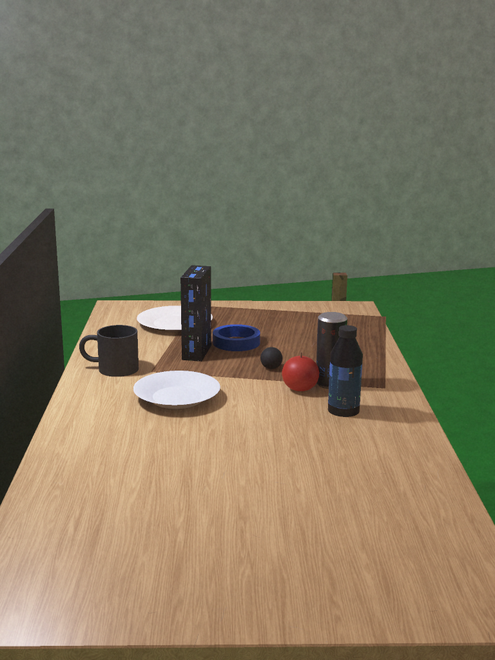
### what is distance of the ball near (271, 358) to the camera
Maybe 1.63 m.

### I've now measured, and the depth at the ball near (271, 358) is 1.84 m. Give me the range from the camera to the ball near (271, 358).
It's 1.84 m, as stated.

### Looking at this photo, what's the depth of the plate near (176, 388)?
1.75 m.

